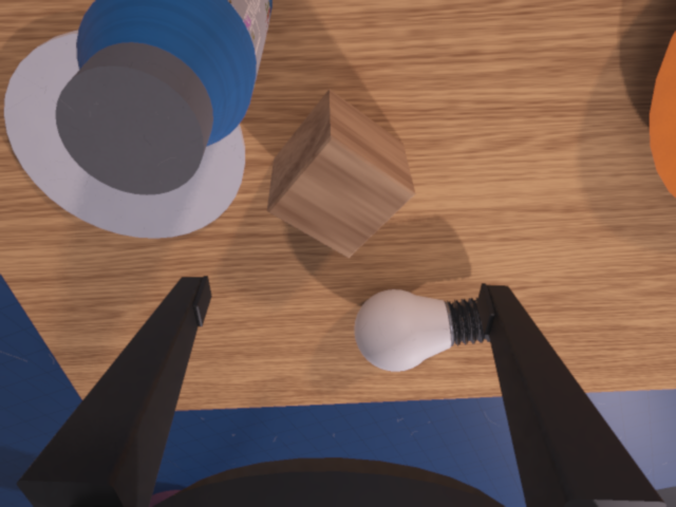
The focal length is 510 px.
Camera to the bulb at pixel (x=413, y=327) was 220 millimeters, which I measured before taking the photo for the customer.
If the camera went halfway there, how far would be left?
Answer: 110 millimeters
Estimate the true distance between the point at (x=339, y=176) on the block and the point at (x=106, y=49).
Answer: 84 millimeters
